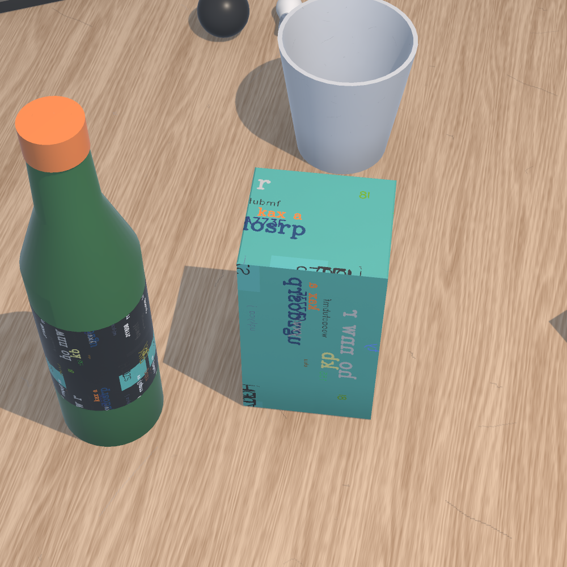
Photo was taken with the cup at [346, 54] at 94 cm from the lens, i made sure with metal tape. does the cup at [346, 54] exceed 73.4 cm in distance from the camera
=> yes
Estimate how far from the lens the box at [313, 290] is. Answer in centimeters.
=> 68.5
